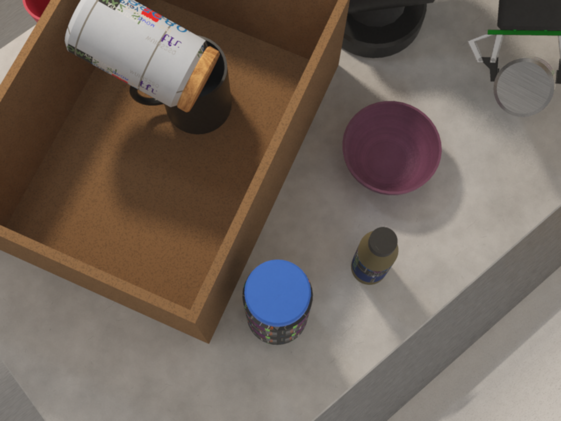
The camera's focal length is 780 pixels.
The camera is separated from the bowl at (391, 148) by 0.99 metres.
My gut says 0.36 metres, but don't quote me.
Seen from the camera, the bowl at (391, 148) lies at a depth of 0.99 metres.
